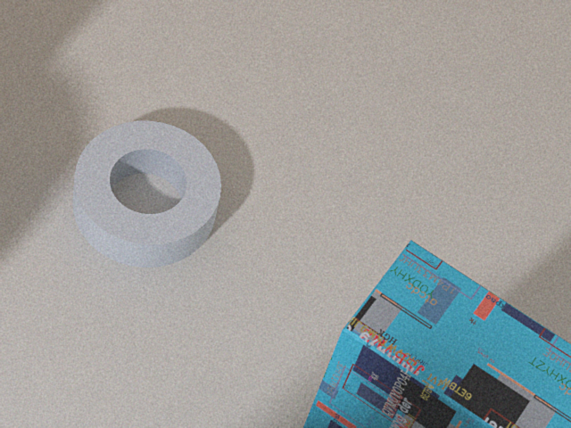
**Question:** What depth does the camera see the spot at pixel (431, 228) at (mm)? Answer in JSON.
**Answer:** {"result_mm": 687}

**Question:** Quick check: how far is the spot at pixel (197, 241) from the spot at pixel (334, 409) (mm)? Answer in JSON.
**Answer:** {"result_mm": 175}

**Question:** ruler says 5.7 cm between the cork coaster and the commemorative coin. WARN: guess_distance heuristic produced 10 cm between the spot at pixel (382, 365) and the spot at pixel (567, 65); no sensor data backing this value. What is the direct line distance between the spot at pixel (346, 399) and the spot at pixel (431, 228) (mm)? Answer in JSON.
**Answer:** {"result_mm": 212}

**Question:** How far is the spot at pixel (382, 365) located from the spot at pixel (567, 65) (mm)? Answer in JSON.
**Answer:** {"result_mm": 327}

